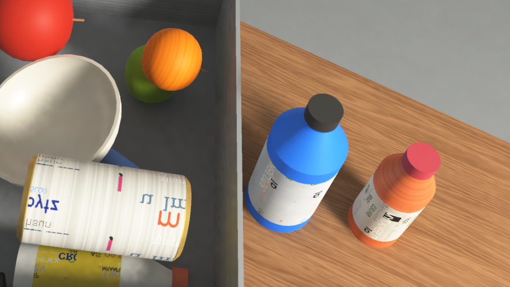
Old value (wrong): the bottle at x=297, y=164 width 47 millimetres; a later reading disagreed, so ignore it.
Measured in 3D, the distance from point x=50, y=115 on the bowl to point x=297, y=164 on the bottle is 228 millimetres.
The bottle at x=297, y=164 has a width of 66 millimetres.
